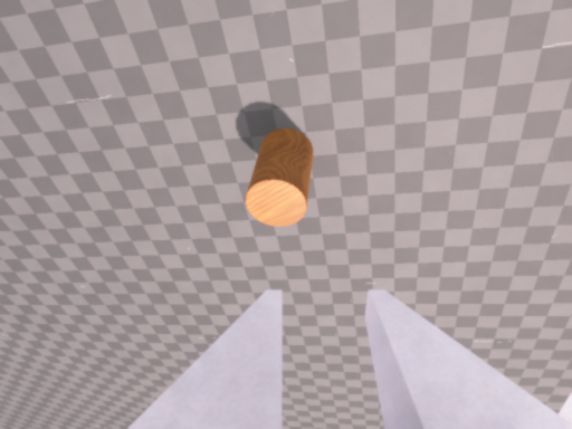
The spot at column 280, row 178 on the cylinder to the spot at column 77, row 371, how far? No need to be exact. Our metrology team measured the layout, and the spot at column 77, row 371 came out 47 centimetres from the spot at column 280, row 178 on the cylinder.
47 centimetres.

